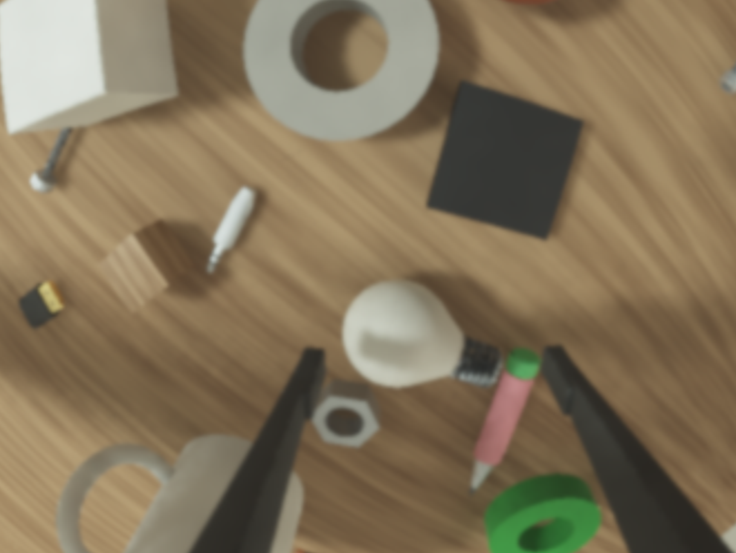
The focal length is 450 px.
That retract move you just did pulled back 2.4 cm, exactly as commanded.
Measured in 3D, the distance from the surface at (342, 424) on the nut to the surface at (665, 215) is 17 cm.
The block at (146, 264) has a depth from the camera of 15 cm.
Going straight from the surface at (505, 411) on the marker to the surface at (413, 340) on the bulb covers 7 cm.
